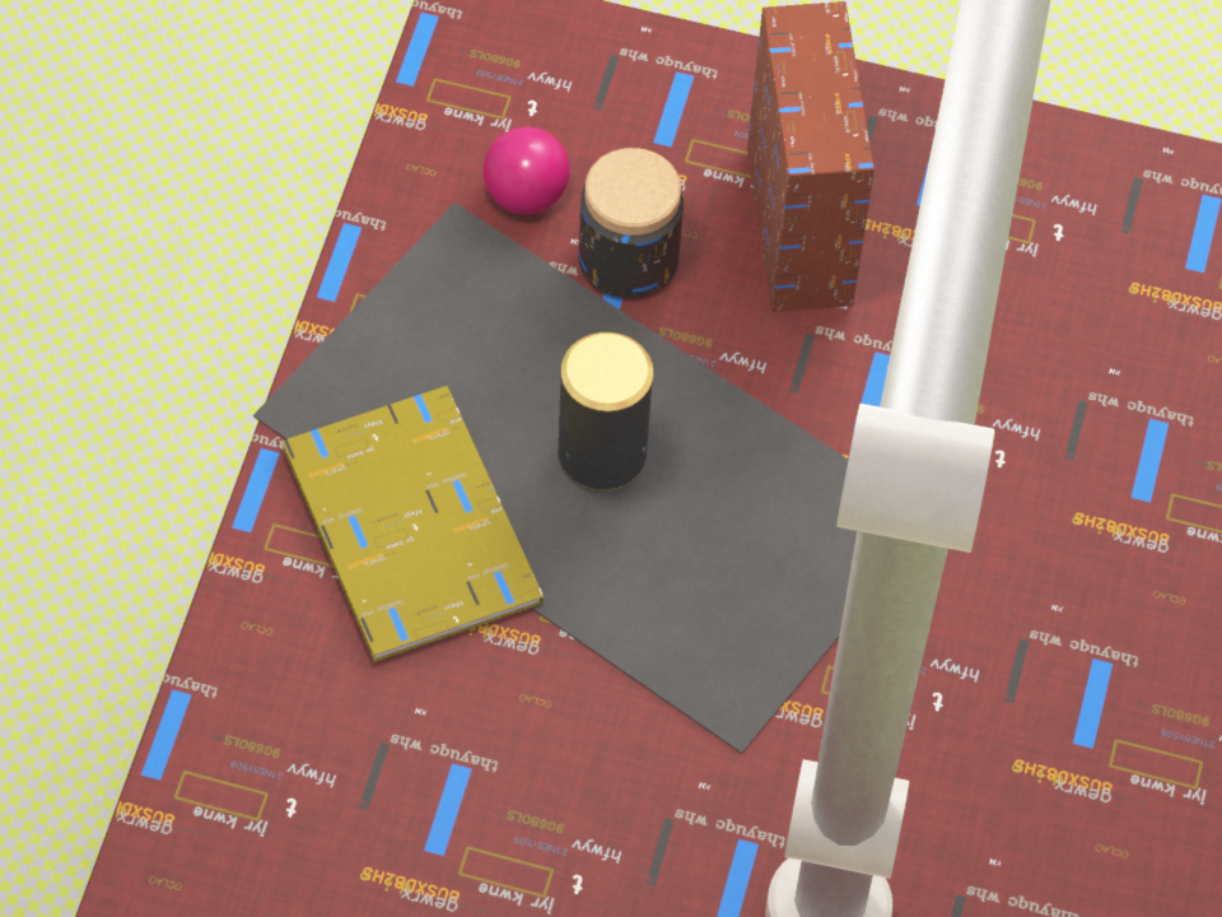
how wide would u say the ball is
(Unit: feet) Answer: Approximately 0.2 feet
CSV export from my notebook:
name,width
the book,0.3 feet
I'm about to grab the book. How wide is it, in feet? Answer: 0.3 feet
